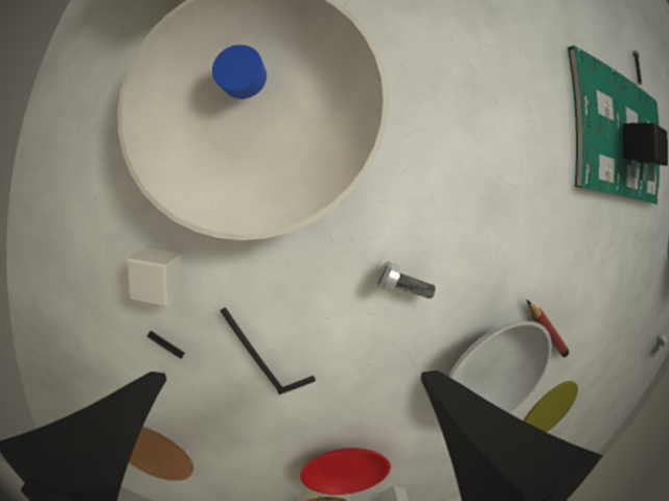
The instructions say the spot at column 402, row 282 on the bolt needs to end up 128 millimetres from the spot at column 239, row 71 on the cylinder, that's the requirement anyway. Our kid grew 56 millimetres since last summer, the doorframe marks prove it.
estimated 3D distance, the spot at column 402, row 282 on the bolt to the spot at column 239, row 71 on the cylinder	154 millimetres
